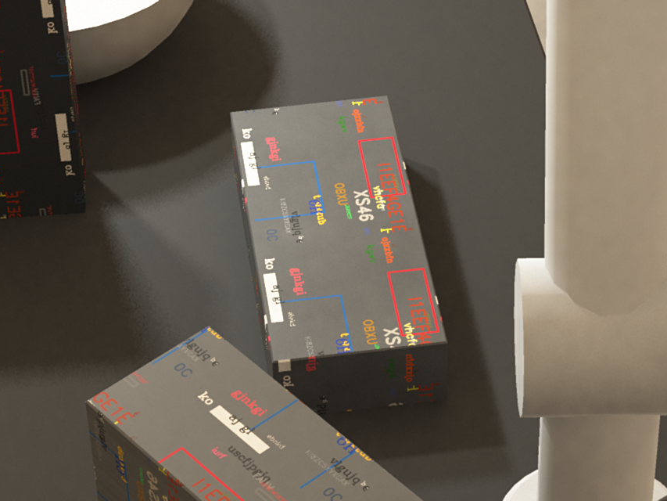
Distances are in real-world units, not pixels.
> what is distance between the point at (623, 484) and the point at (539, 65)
40.6 cm
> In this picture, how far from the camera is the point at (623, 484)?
111.2 cm
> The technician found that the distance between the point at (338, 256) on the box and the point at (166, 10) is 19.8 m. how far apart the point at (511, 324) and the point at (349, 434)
11 cm
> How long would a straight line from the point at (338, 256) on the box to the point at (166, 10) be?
I think there's been a mix-up: it looks like 19.8 cm, not 19.8 m.
